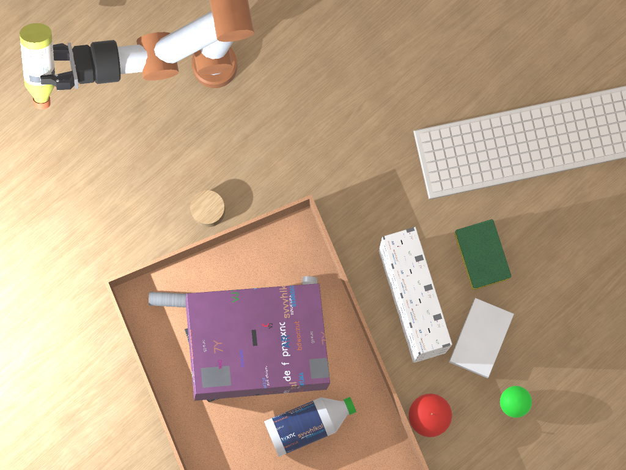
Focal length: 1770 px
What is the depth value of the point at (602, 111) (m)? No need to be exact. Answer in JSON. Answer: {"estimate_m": 3.3}
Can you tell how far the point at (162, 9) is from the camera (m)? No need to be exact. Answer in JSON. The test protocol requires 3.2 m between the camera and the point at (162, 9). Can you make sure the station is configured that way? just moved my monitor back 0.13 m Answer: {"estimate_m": 3.3}
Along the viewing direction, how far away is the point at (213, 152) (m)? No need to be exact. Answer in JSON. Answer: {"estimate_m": 3.3}
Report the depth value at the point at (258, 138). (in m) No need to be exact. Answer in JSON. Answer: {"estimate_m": 3.3}
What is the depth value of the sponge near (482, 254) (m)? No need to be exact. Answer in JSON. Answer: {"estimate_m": 3.2}
